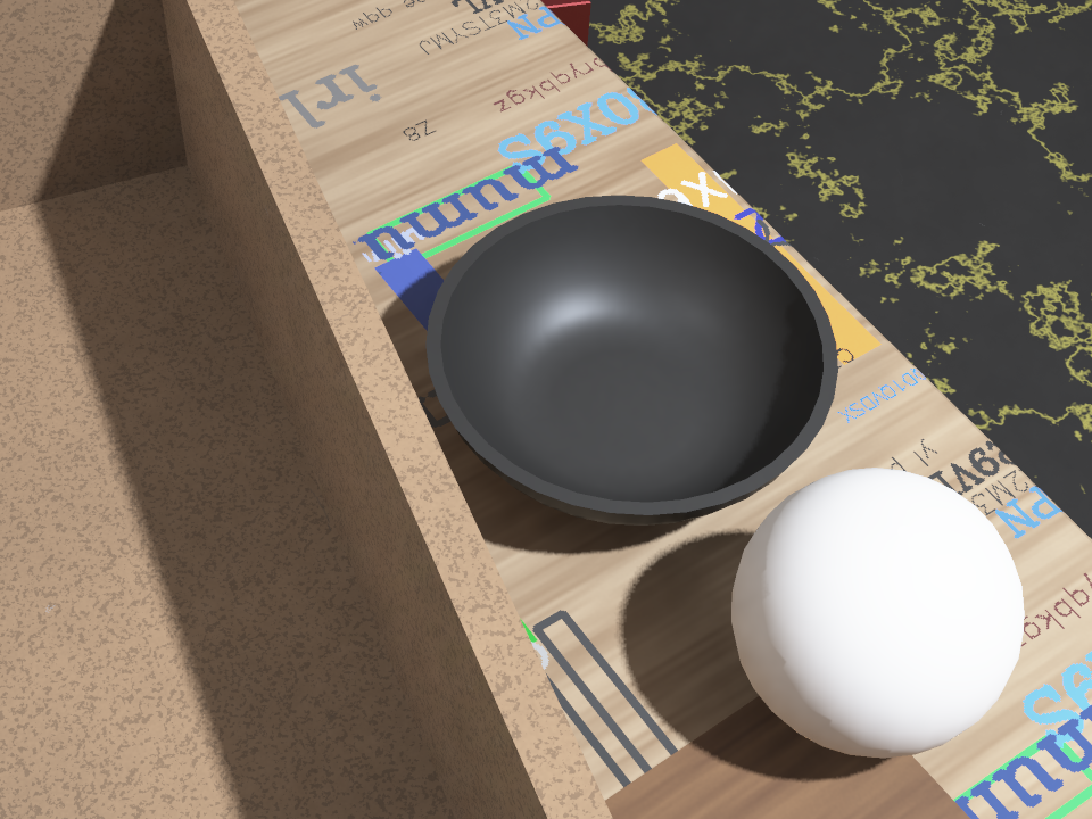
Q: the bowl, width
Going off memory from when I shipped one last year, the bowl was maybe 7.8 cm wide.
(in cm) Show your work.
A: Distance from the camera ≈ 36.8 cm
Opposite edges: (429, 321), (832, 399)
Size in pixels = √((832 − 429)² + (399 − 321)²) = 410 px
Focal length ≈ 1800 px
True size = distance from the camera × size in pixels / focal length = 36.8 × 410 / 1800 = 8.4 cm
